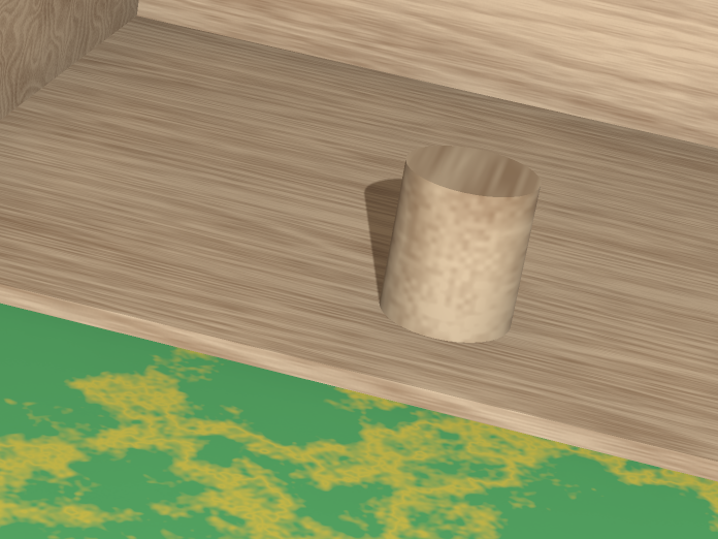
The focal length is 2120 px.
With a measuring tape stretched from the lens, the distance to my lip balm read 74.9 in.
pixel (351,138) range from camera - 31.1 in
